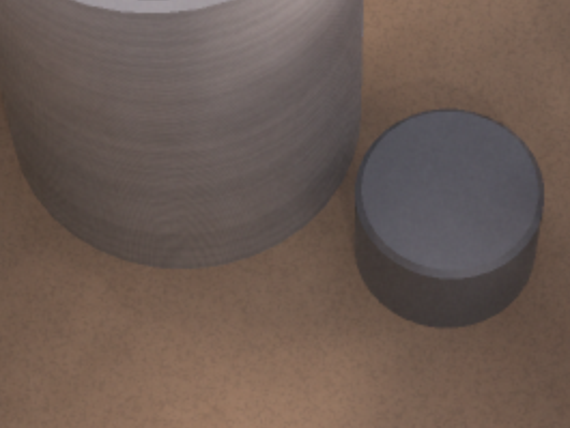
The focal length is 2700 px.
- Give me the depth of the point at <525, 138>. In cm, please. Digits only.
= 61.2
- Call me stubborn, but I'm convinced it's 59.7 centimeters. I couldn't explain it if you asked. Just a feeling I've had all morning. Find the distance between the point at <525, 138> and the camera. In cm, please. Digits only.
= 61.2
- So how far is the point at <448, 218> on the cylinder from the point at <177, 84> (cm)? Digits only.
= 7.8
